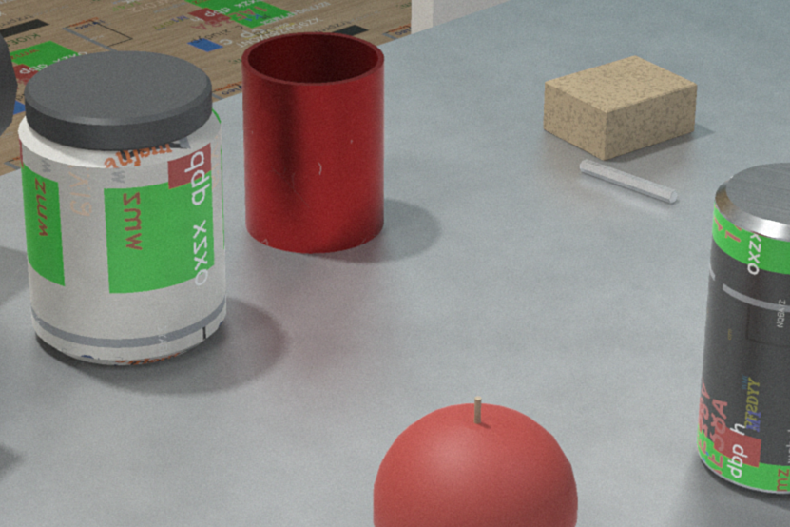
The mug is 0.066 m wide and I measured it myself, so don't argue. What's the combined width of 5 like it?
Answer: 0.33 m
